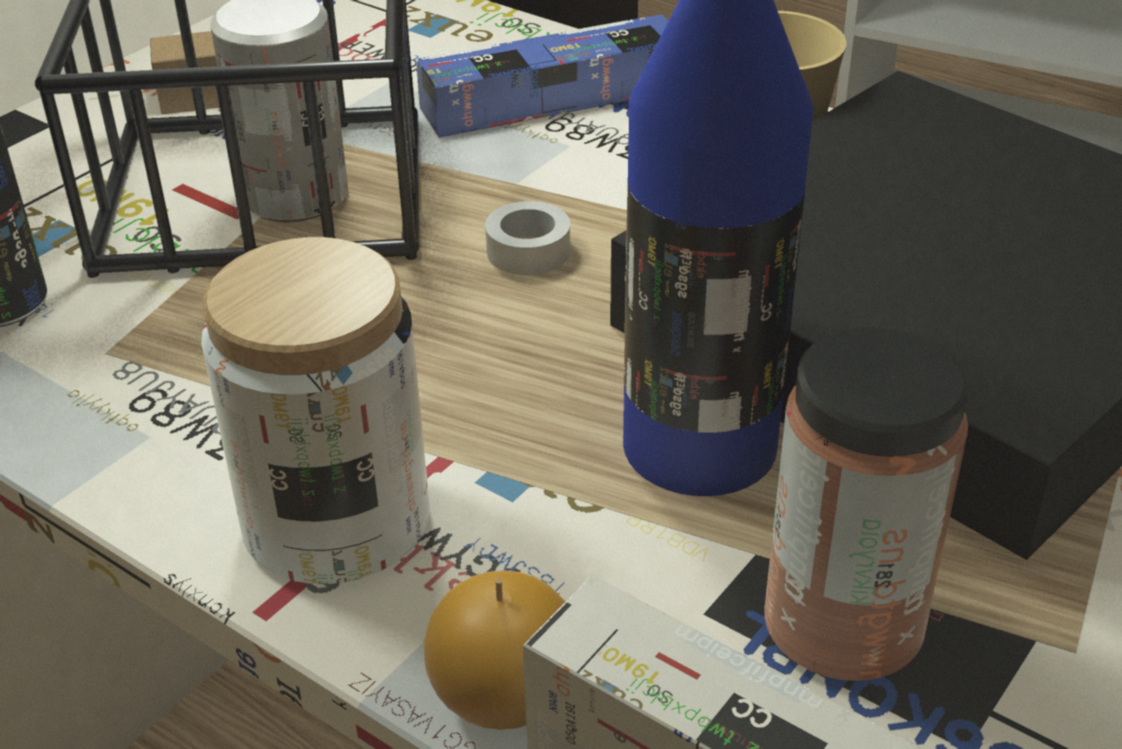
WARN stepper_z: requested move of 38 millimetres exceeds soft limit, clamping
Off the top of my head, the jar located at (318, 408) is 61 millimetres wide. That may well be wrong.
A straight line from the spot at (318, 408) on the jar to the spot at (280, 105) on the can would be 306 millimetres long.
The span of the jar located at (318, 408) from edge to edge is 84 millimetres.
